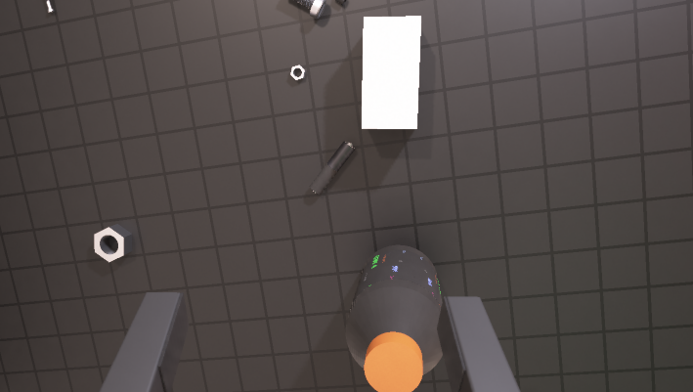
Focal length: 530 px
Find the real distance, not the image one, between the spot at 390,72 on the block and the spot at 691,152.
About 22 centimeters

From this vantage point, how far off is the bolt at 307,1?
About 38 centimeters

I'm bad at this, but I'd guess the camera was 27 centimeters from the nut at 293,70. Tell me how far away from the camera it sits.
About 39 centimeters

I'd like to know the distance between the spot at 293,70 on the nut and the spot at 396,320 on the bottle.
About 20 centimeters

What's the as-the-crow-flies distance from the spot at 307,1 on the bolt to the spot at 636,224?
About 28 centimeters

